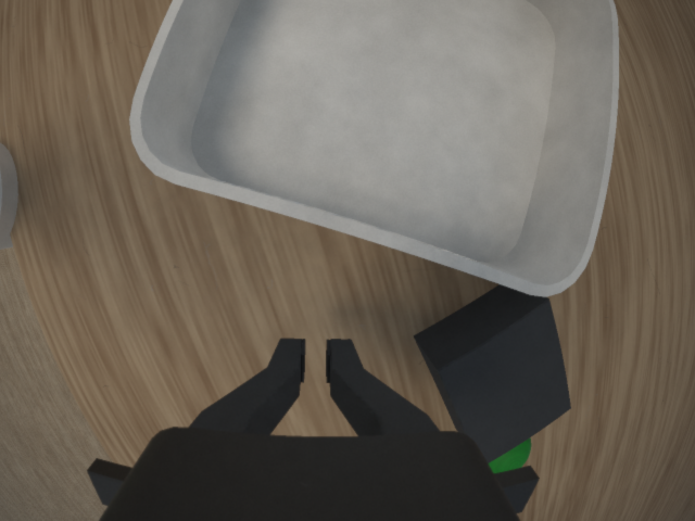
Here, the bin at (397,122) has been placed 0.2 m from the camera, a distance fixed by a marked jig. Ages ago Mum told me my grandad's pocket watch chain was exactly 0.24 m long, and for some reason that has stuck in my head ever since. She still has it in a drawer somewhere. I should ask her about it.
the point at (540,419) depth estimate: 0.19 m.
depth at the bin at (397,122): 0.2 m.
